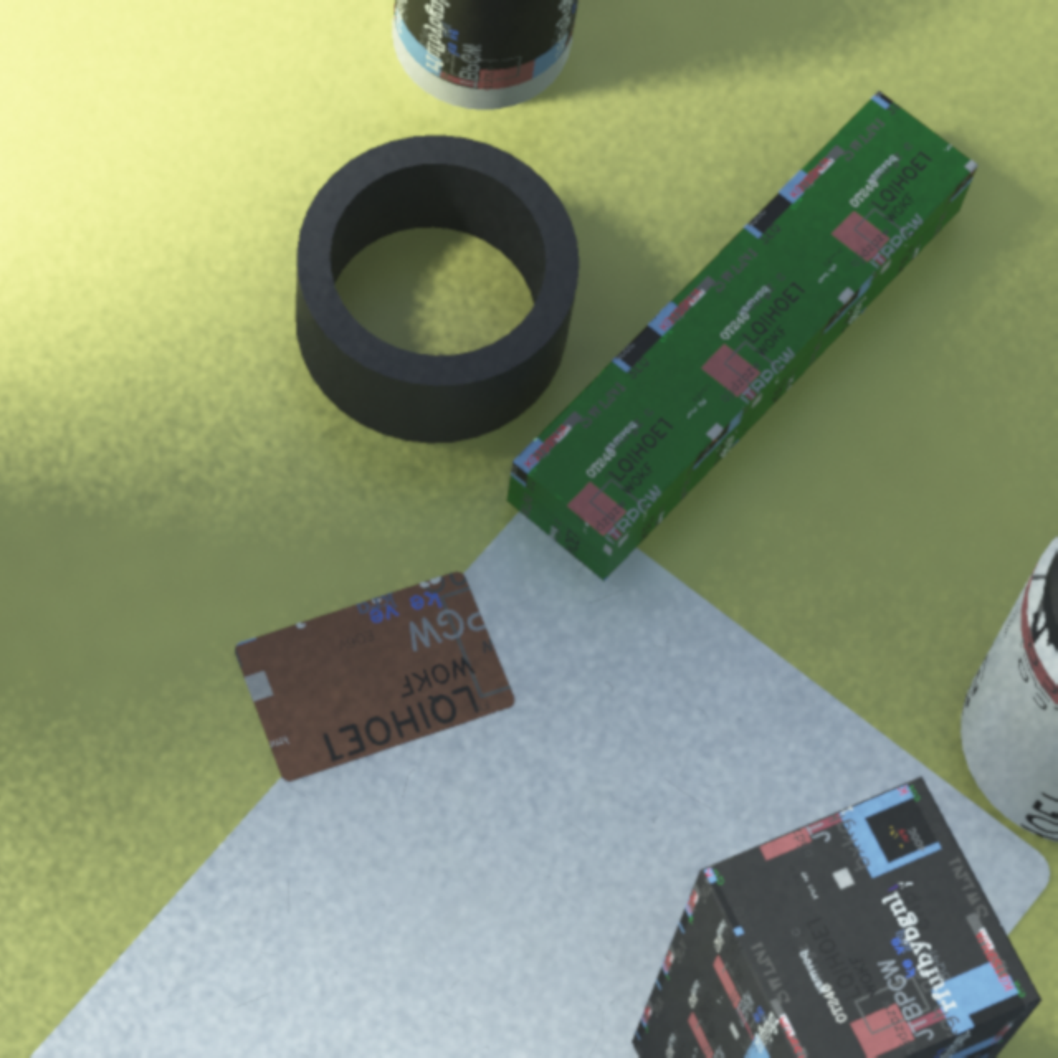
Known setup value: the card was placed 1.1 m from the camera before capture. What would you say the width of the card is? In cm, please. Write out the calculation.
Depth = 110.0 cm (given)
Edge pixels: (351, 605), (398, 744)
Apparent size = sqrt((398 - 351)^2 + (744 - 605)^2) = 147 px
Focal length ≈ 3350 px
Actual size = depth * apparent size / focal length = 110.0 * 147 / 3350 = 4.8 cm
